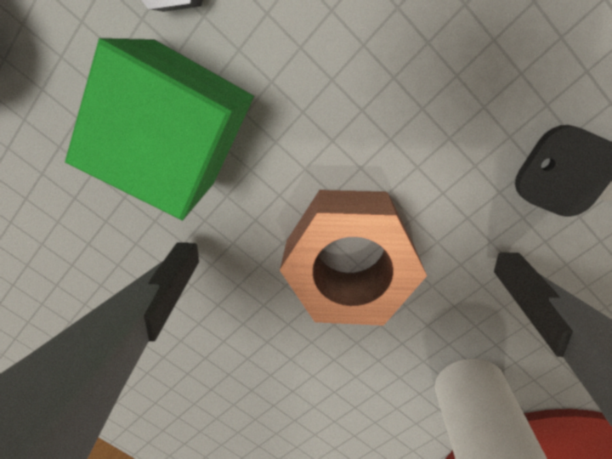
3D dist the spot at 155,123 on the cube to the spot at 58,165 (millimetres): 62
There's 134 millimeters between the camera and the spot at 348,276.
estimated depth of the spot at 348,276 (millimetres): 134
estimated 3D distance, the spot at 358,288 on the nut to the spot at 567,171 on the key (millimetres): 70
